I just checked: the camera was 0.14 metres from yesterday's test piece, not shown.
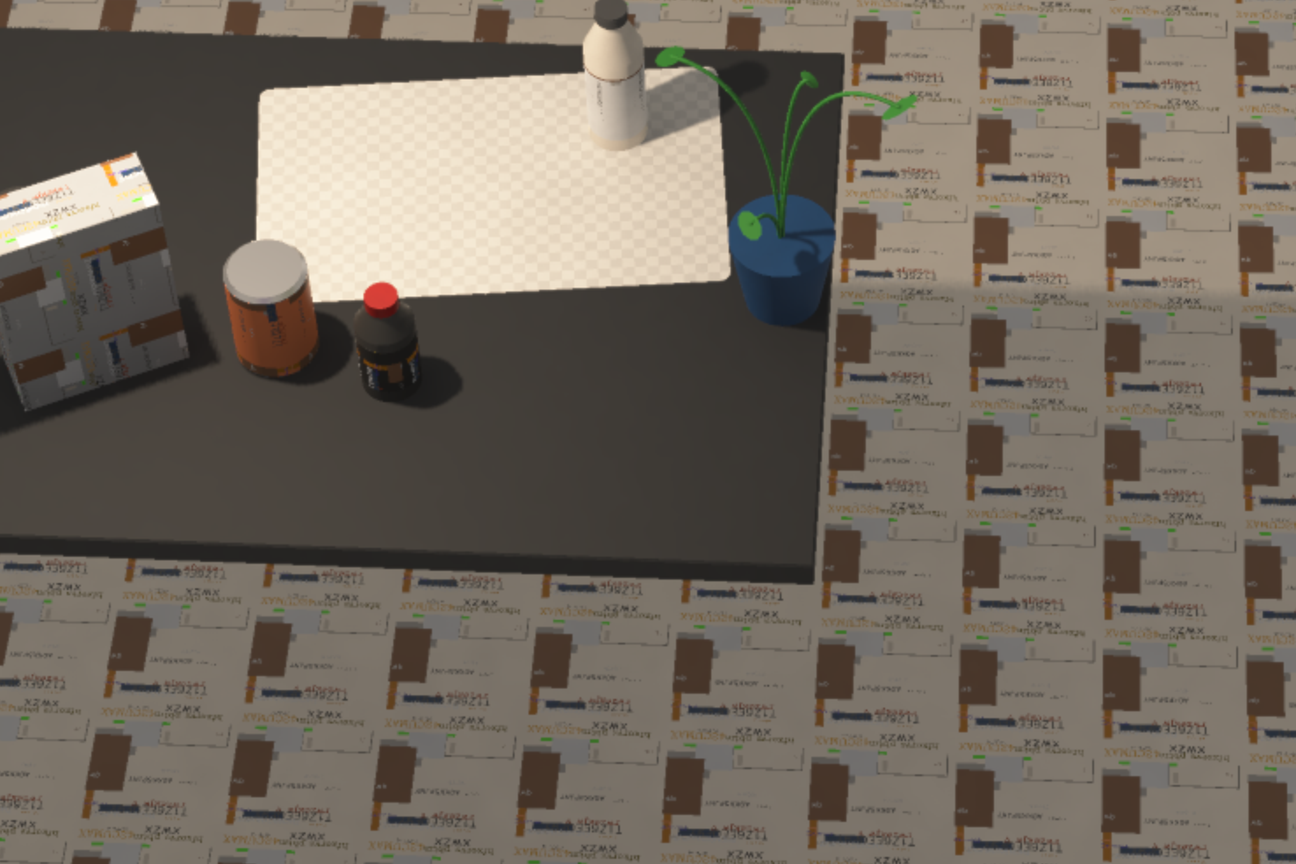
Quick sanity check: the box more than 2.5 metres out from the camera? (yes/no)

Yes

